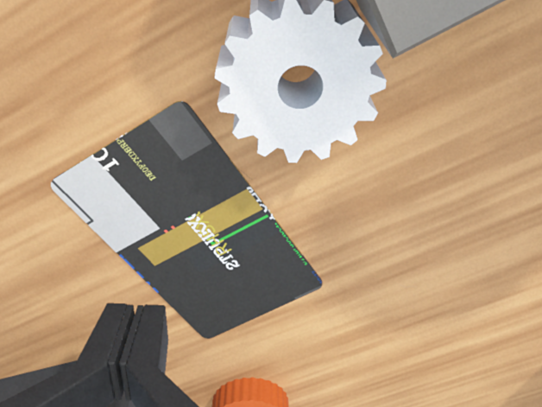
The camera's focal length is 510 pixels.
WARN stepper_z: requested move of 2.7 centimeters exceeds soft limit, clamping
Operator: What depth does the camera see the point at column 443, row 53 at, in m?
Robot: 0.142
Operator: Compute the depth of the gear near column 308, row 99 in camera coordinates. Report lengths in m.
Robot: 0.134
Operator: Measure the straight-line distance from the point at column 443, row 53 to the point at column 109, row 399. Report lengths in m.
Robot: 0.126
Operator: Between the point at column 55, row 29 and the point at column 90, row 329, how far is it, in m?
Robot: 0.115
